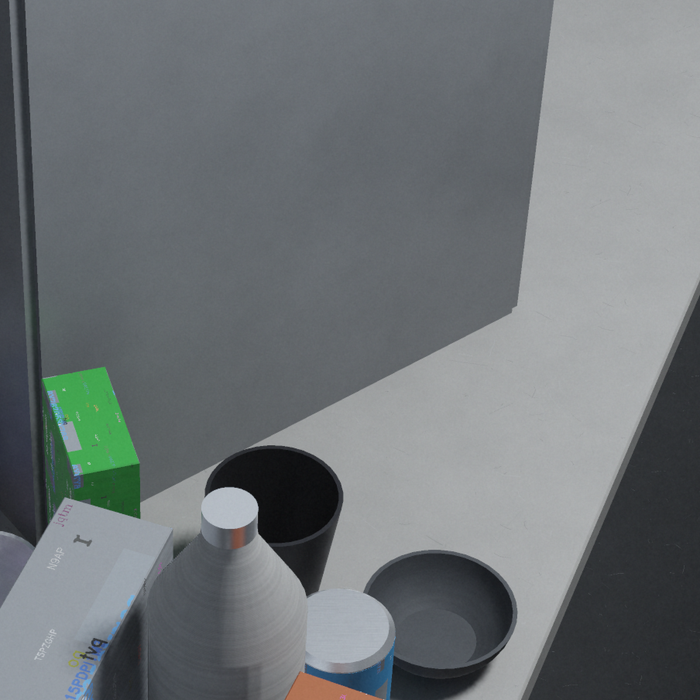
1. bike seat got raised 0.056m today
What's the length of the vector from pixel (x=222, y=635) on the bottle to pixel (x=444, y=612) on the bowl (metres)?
About 0.37m.
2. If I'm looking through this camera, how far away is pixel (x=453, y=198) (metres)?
That's 1.89m.
